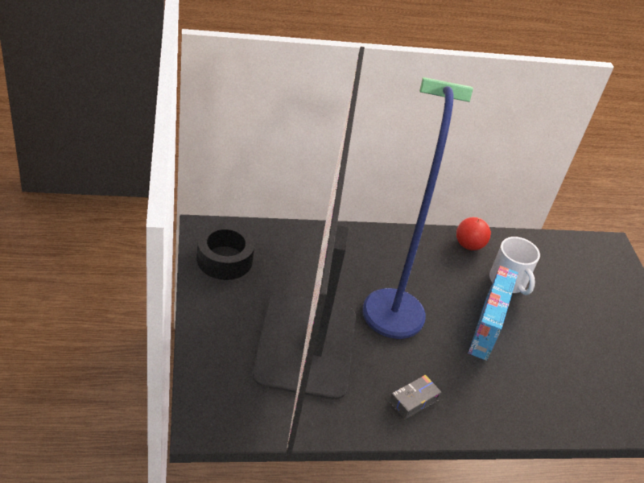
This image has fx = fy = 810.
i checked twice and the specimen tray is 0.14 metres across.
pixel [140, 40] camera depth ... 2.45 metres
